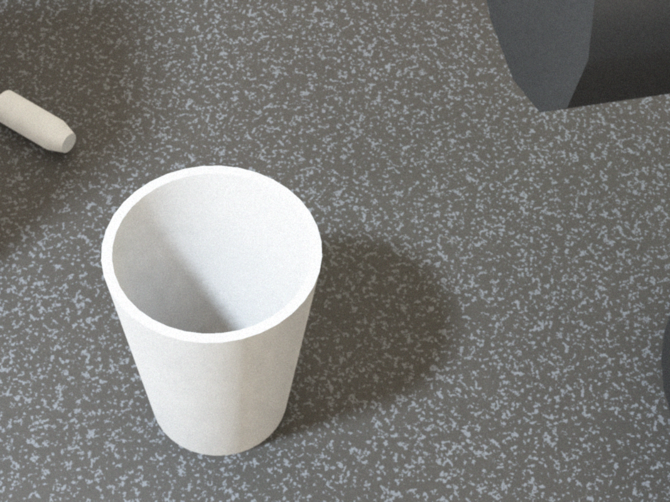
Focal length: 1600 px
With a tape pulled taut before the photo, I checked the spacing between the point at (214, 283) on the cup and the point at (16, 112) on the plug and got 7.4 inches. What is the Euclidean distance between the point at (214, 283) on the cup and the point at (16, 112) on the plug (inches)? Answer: I get 7.4 inches.
